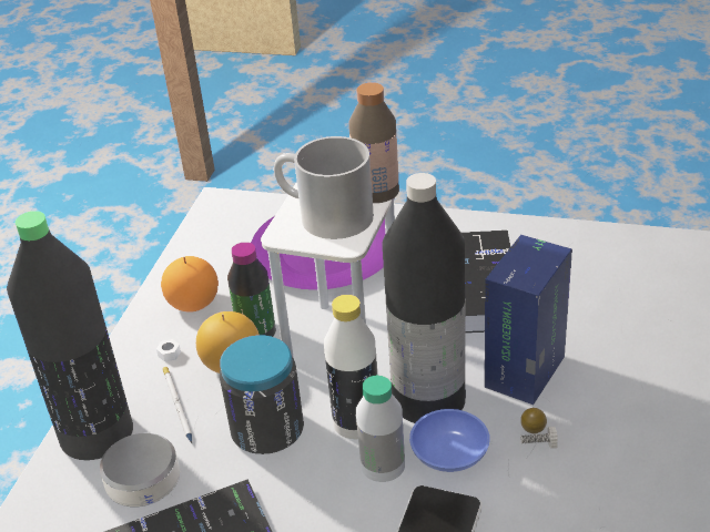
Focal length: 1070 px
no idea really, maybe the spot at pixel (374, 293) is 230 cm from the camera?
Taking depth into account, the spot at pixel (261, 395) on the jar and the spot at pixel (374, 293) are 32.4 cm apart.
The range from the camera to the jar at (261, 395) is 116.3 cm.
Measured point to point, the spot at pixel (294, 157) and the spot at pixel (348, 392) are 26.8 cm apart.
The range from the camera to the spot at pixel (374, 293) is 144.2 cm.
